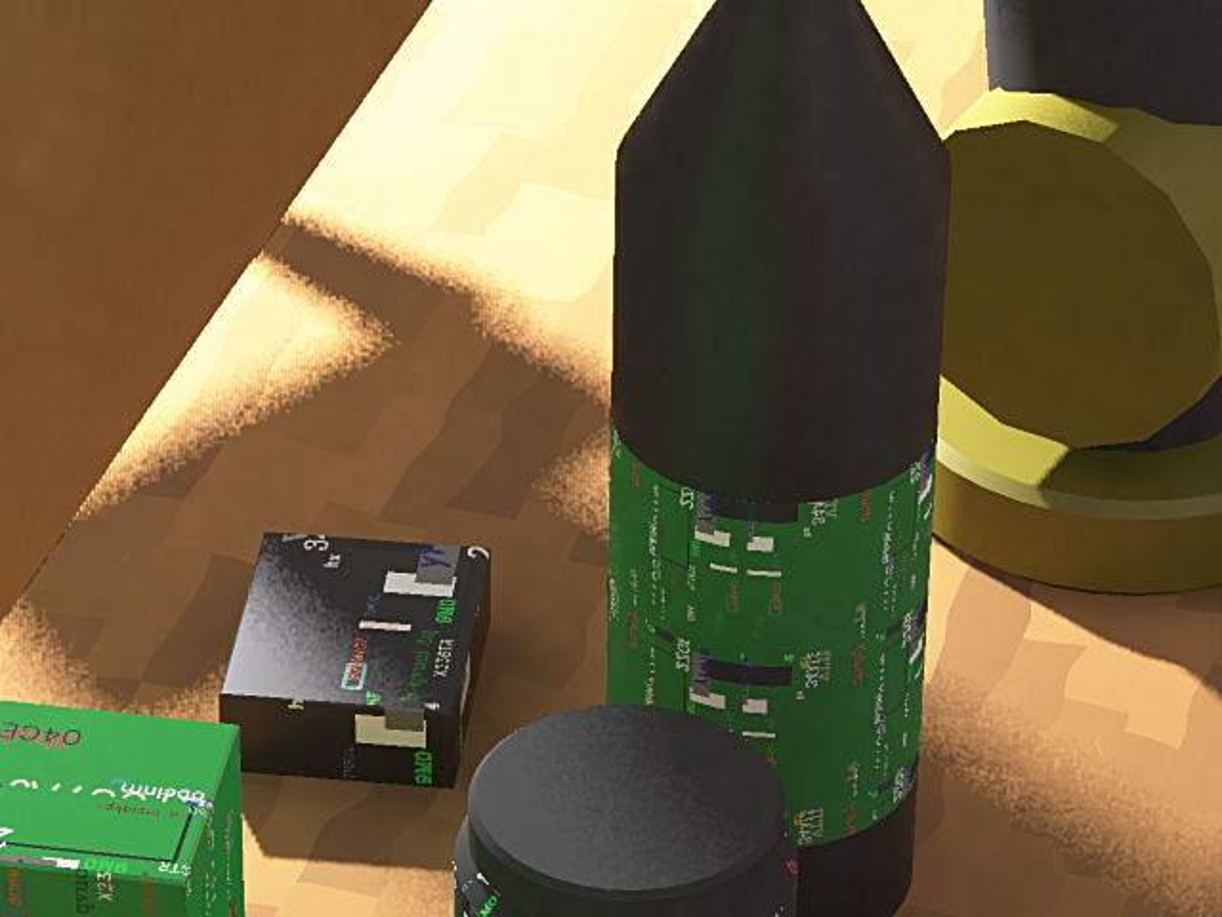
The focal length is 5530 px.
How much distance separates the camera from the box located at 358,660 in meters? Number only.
1.61
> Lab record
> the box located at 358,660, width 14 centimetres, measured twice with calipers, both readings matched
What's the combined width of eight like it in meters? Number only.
1.12
